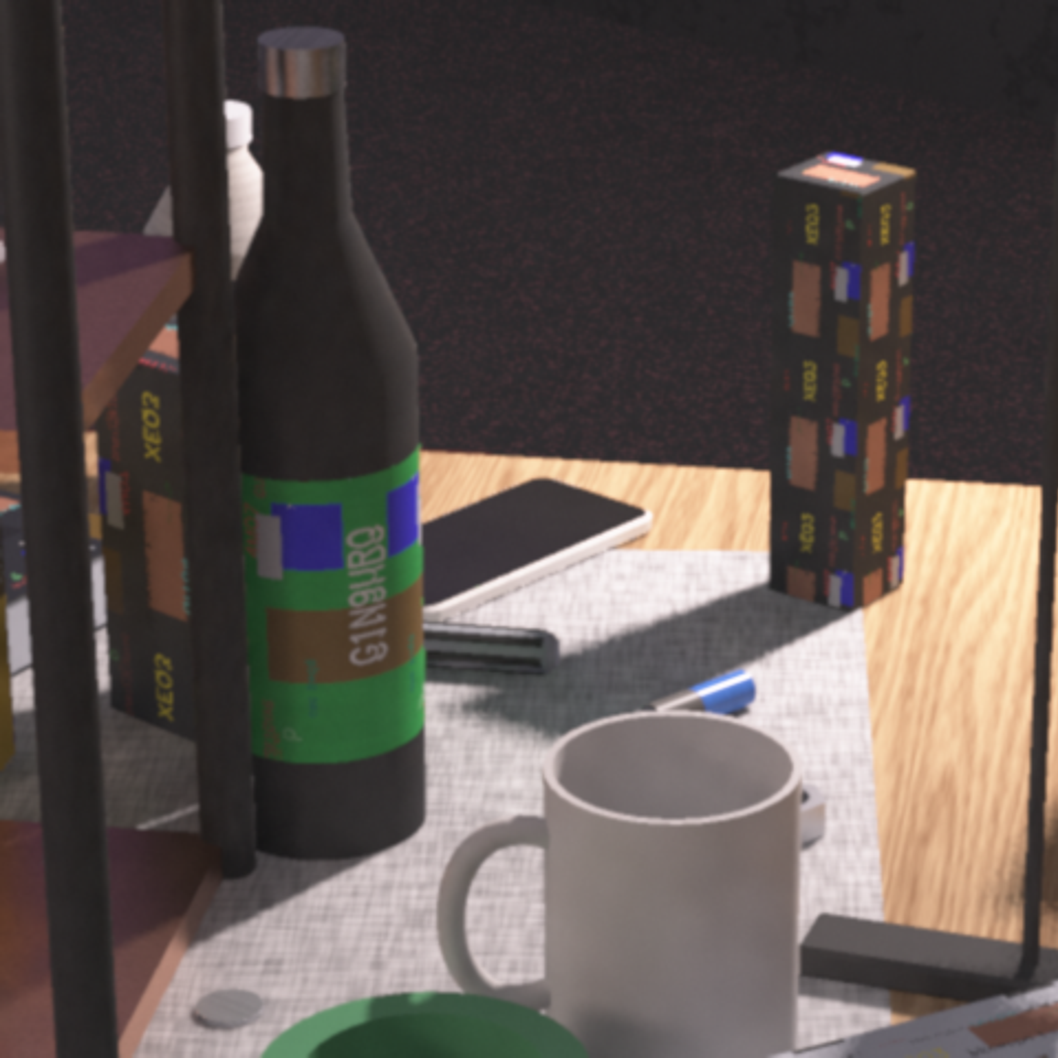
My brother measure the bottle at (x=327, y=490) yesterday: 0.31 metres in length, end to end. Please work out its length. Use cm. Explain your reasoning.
True span = 31.0 cm, as given
There's nothing to calculate: the length is 31.0 cm.
